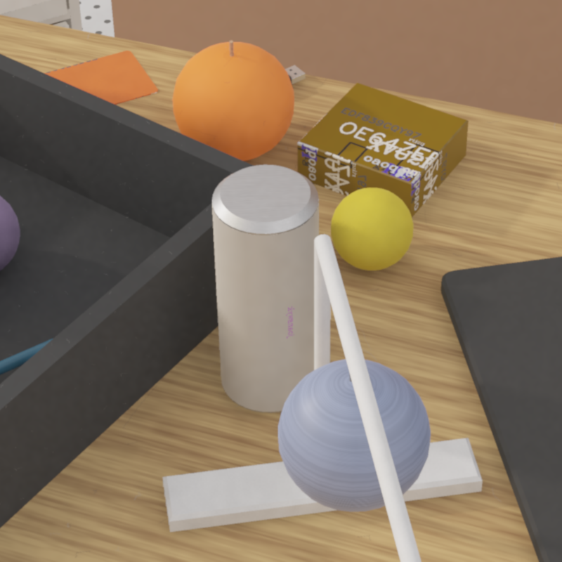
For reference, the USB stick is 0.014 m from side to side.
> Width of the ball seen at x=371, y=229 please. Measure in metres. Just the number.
0.047
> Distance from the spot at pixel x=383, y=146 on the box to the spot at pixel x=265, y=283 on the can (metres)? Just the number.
0.222
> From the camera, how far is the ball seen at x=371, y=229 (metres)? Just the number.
0.984
